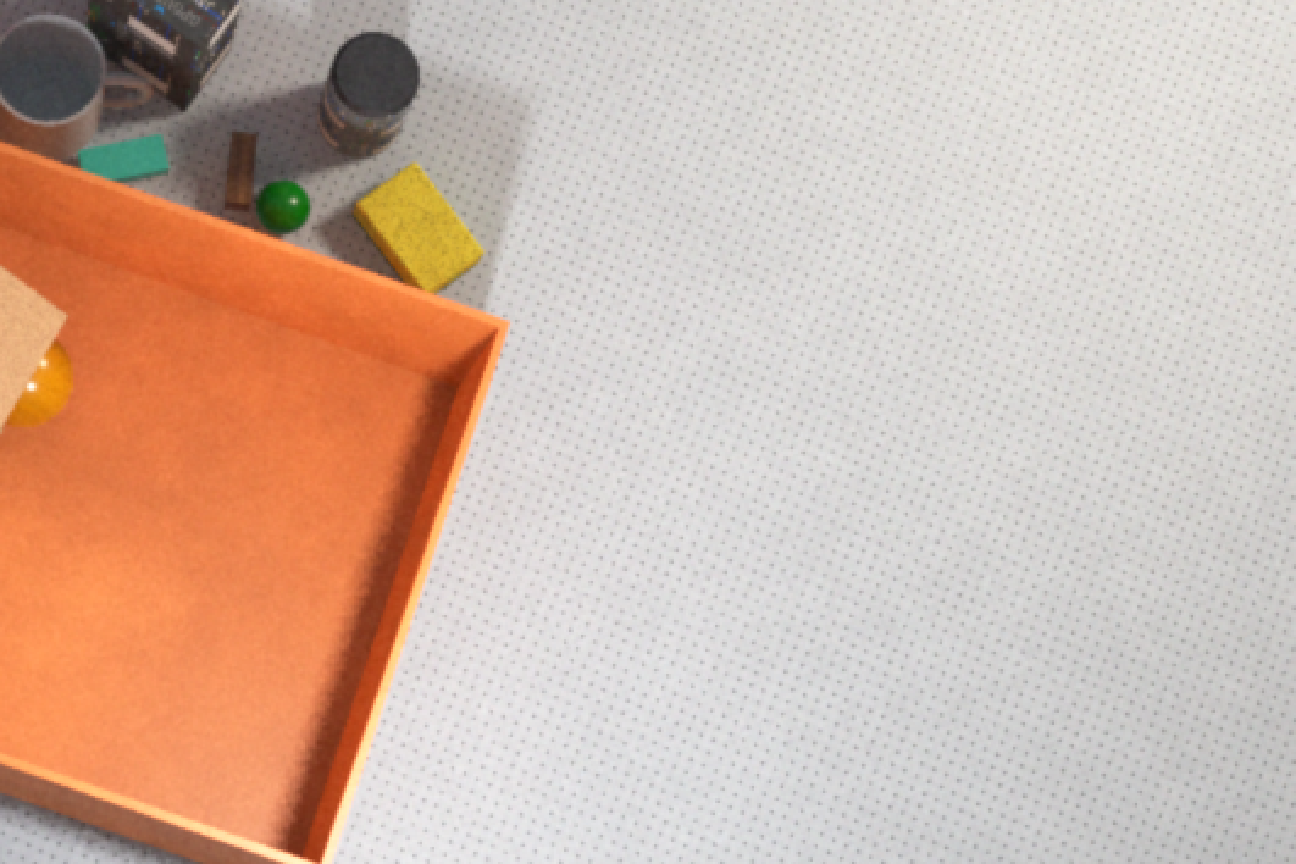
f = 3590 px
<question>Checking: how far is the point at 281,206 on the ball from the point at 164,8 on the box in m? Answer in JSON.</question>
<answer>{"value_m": 0.2}</answer>
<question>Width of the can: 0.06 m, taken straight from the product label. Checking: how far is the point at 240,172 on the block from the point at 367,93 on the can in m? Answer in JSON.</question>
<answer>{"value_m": 0.13}</answer>
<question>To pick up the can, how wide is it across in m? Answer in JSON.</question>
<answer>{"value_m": 0.06}</answer>
